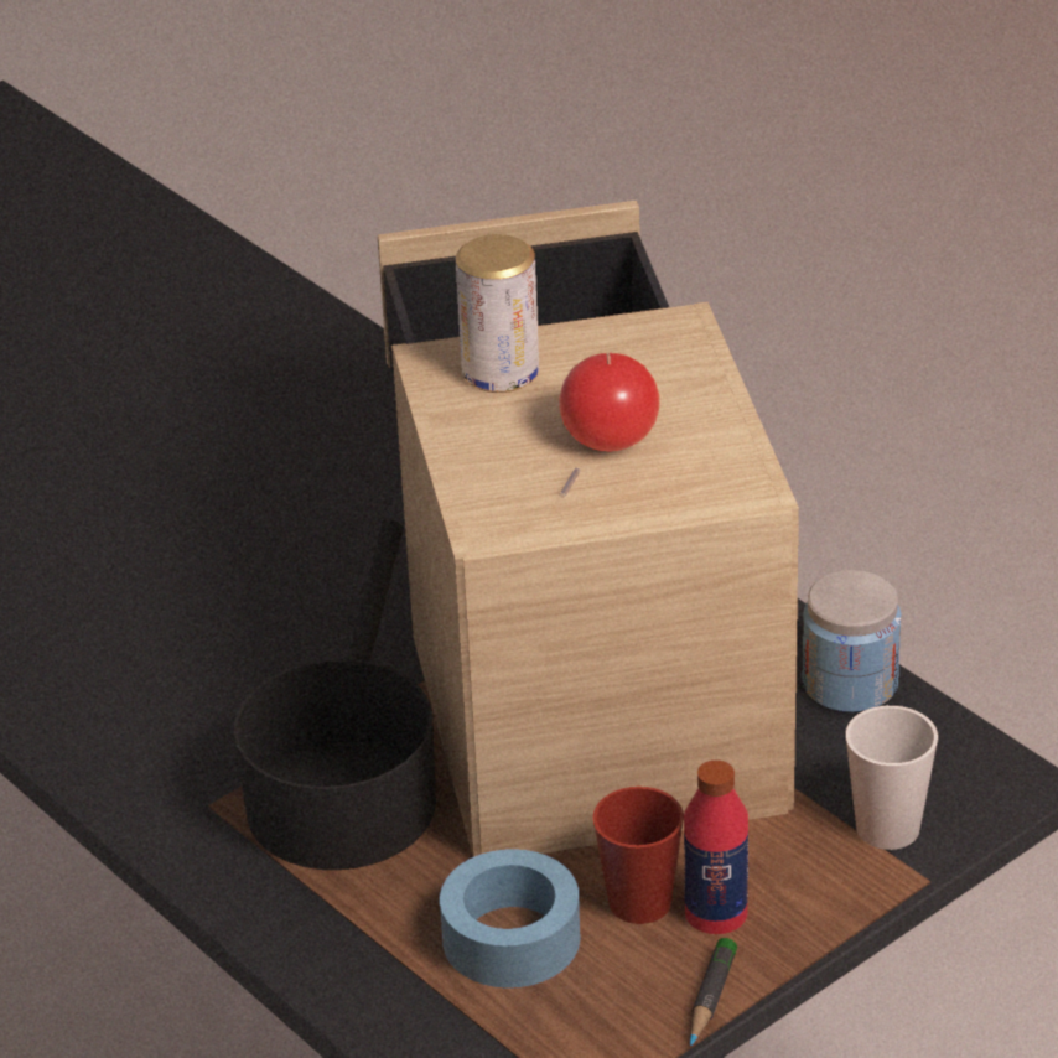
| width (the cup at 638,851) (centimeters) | 6 |
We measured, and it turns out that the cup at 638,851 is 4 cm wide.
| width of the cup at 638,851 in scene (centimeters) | 4 |
